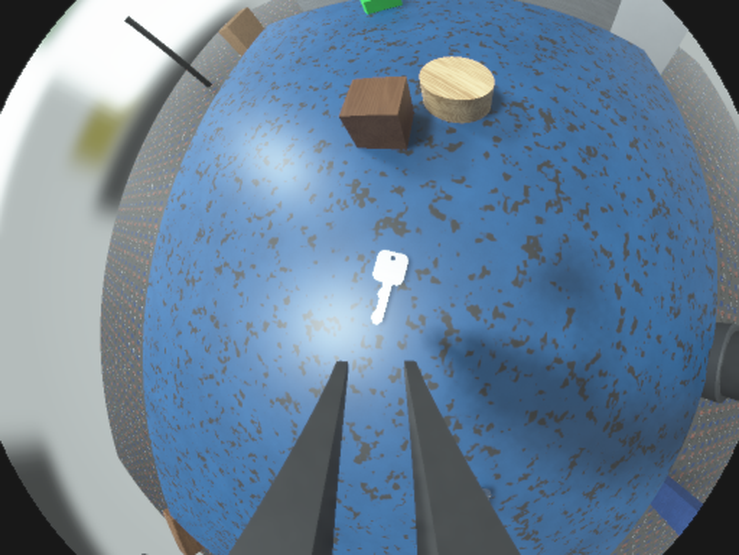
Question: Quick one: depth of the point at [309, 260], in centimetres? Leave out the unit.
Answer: 19.3

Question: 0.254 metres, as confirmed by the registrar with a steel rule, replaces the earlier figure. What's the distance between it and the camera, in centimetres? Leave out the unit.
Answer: 25.4

